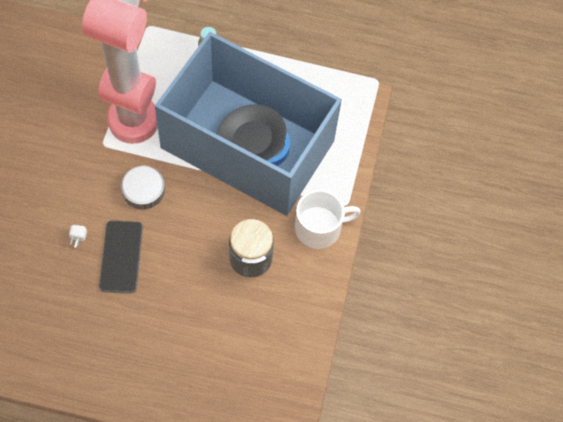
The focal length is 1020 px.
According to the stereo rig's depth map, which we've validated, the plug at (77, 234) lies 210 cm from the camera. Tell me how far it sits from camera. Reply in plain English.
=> No need to estimate: it's 210 cm.
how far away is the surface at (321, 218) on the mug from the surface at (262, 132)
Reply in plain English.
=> 23 cm
